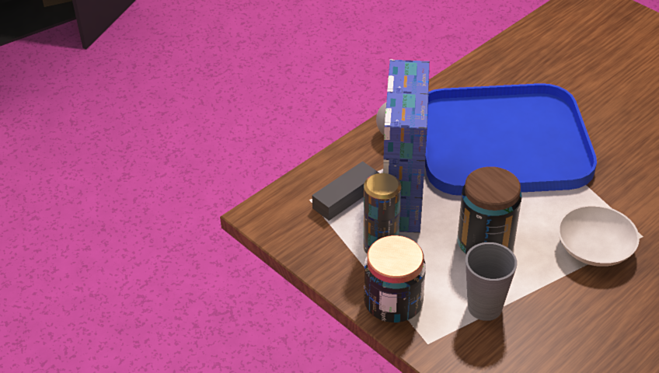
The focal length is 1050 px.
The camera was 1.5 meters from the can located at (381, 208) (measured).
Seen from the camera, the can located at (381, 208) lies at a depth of 1.5 meters.
